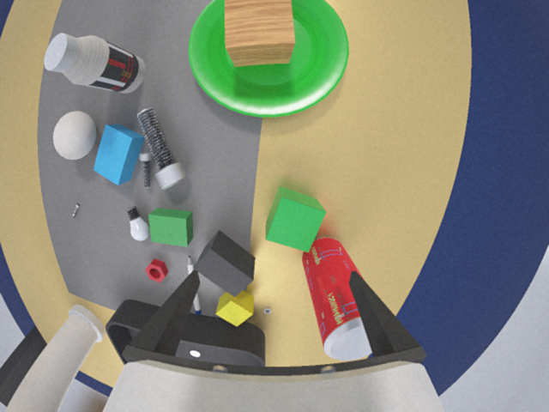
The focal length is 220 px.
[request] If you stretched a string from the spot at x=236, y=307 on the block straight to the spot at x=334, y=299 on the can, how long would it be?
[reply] About 13.5 centimeters apart.
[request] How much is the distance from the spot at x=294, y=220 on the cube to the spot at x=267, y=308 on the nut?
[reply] About 15.2 centimeters apart.
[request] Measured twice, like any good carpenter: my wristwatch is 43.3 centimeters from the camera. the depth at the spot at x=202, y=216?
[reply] Estimated at 24.2 centimeters.
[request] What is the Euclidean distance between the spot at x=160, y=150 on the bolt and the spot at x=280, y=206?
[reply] Roughly 12.8 centimeters.
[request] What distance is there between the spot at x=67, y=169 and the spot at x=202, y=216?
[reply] The distance is about 21.8 centimeters.
